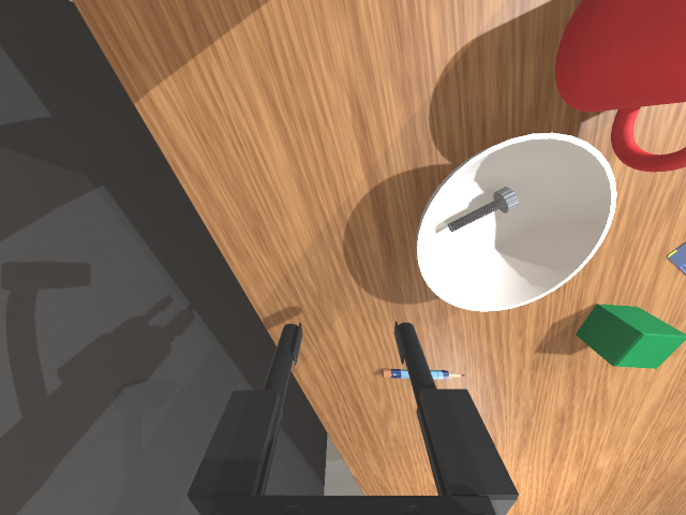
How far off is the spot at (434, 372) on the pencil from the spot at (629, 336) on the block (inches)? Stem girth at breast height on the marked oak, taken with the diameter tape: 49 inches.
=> 7.2 inches
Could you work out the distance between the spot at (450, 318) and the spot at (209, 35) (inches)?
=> 12.3 inches
